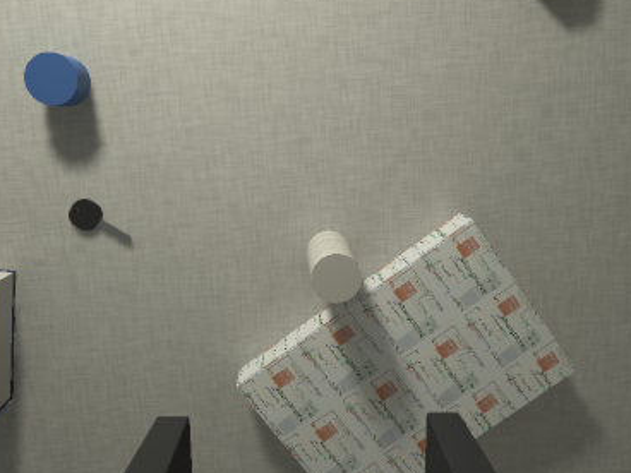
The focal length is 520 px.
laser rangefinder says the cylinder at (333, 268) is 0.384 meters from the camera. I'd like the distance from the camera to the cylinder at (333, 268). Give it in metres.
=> 0.384 meters.
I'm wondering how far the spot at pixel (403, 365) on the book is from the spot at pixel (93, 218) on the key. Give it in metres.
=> Approximately 0.292 meters.
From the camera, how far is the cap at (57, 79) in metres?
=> Approximately 0.394 meters.
